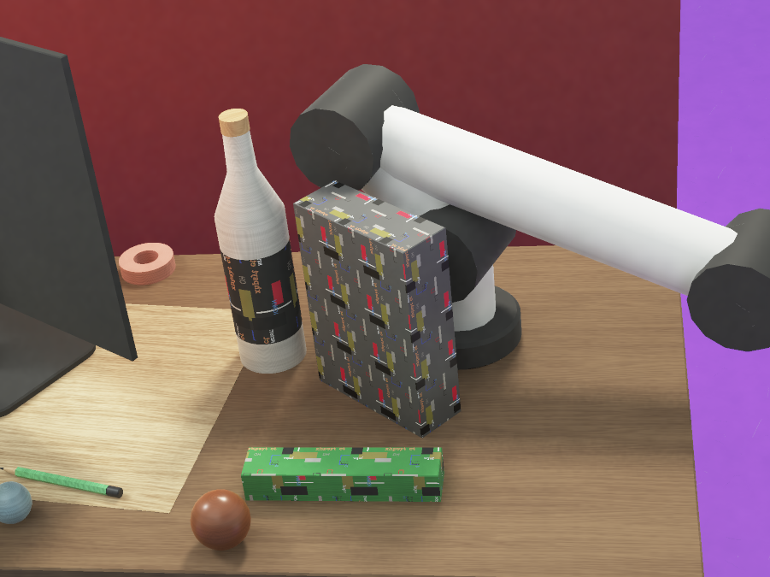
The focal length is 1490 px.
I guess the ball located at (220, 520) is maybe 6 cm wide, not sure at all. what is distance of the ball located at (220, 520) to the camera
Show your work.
Actual span ≈ 5.7 cm
Edge pixels: (199, 541), (242, 498)
Apparent span = √((242 - 199)² + (541 - 498)²) = 61 px
Depth = focal length · actual span / apparent span = 1490 · 5.7 / 61 = 139.2 cm
